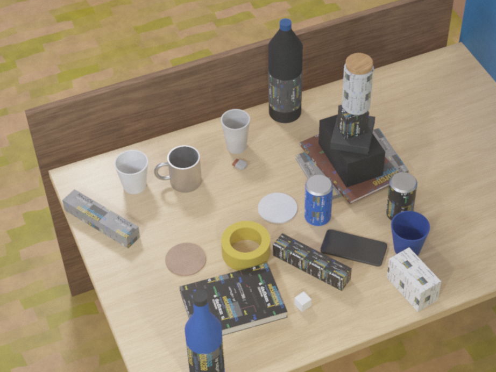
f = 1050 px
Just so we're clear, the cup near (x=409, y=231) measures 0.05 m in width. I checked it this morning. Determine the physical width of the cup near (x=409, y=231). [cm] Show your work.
Physical size ≈ 5.0 cm, as given
No estimate is needed, so the answer is 5.0 cm.
